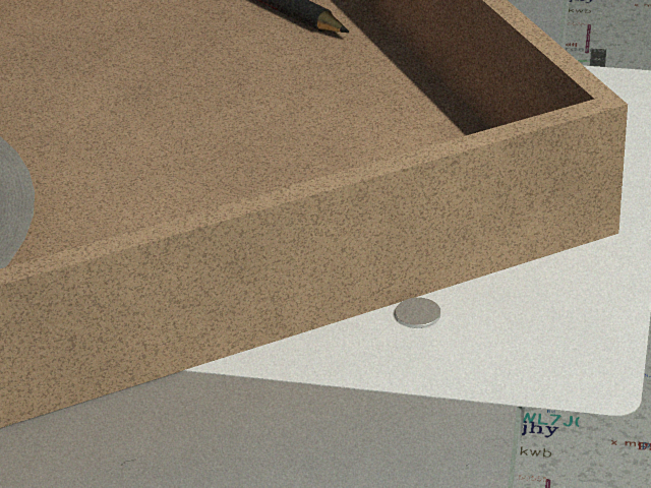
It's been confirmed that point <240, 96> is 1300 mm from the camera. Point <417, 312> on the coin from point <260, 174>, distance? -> approx. 175 mm
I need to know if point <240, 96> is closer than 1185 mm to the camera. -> no
